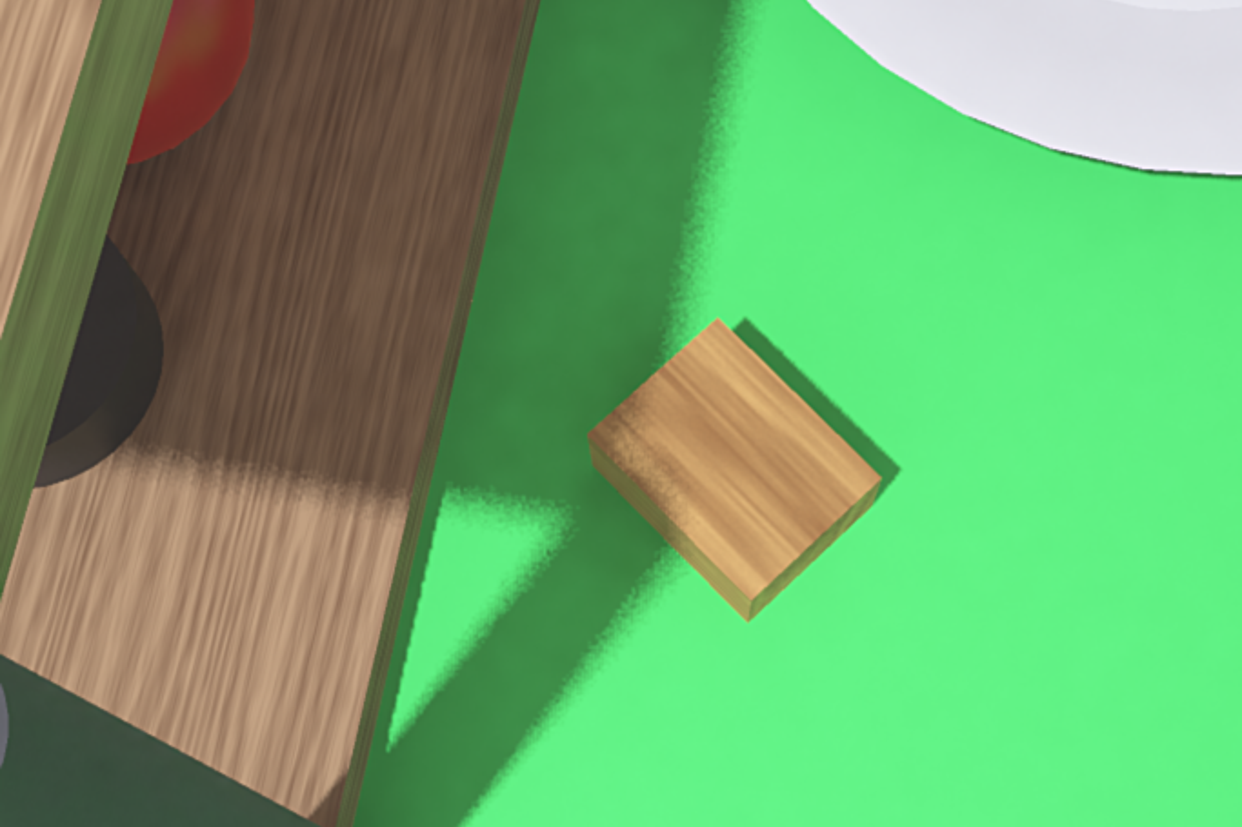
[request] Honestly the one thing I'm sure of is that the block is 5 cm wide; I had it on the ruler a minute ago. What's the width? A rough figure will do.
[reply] 5 cm.
